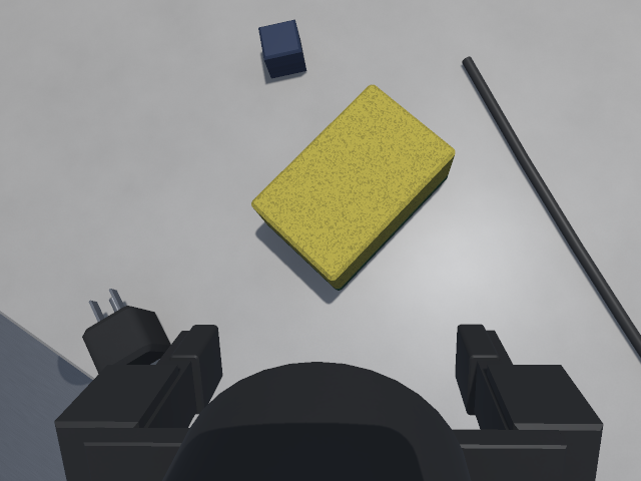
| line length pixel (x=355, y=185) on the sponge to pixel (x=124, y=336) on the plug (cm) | 15 |
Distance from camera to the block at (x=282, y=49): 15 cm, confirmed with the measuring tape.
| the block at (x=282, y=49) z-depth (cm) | 15 |
